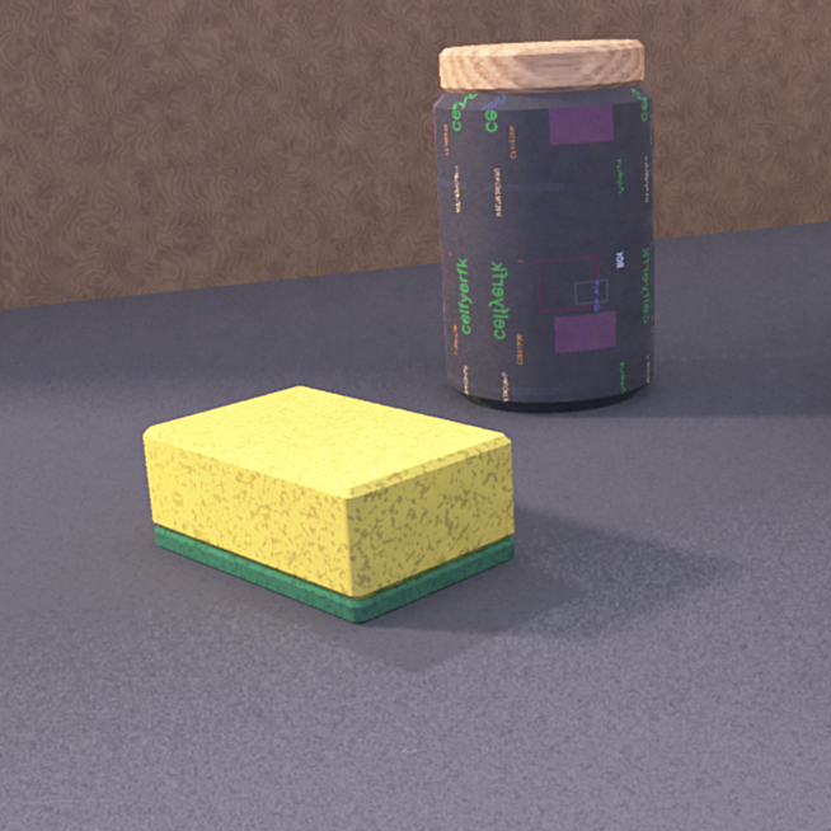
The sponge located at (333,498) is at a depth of 346 mm.
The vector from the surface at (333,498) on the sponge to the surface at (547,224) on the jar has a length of 189 mm.
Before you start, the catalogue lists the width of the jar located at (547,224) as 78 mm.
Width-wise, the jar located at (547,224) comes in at 78 mm.
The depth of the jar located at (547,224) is 498 mm.
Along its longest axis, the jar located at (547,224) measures 130 mm.
